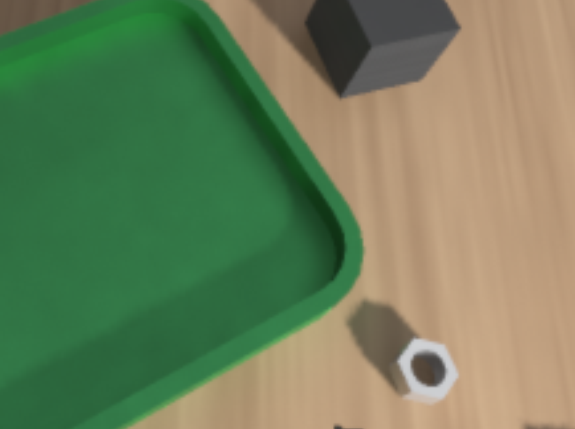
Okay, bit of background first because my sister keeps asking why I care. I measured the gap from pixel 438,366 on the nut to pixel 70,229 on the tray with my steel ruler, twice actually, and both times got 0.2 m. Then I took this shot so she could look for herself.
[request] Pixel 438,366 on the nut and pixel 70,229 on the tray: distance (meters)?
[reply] 0.2 m
